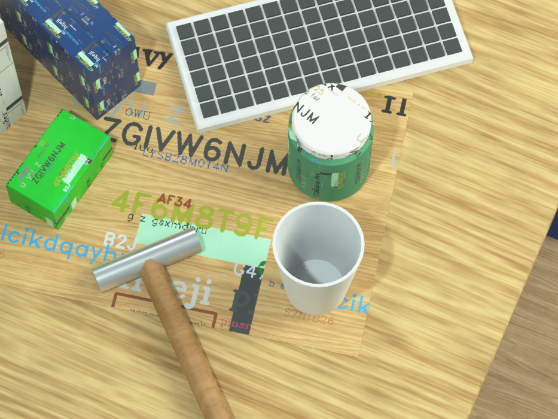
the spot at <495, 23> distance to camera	2.13 m
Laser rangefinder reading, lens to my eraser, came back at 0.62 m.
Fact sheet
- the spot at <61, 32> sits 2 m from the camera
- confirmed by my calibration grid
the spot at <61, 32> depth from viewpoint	2 m
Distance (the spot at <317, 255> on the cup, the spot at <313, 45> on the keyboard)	0.24 m
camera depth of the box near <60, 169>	2.01 m
